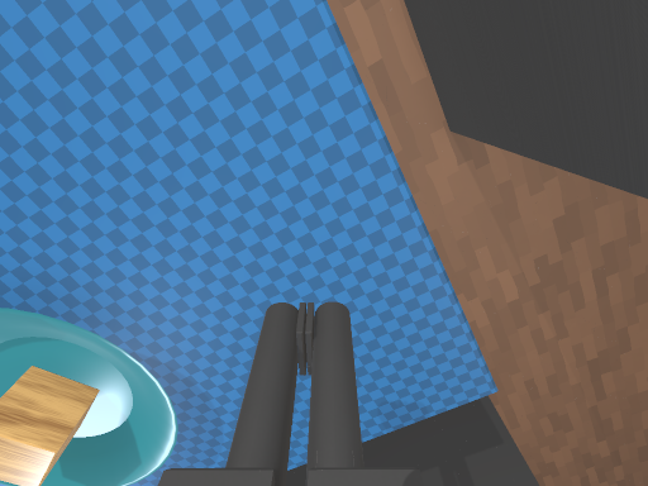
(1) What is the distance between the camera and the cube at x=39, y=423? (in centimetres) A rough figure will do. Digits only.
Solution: 20
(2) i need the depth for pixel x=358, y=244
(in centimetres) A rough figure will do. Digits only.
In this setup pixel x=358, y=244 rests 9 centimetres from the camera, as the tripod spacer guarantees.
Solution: 9
